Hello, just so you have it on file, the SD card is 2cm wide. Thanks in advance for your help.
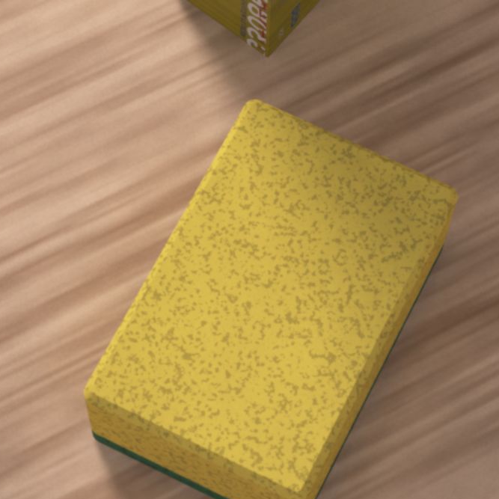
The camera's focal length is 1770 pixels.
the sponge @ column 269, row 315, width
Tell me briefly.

Looks like 6.5cm.

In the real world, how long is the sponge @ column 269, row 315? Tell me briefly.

Roughly 10.1cm.

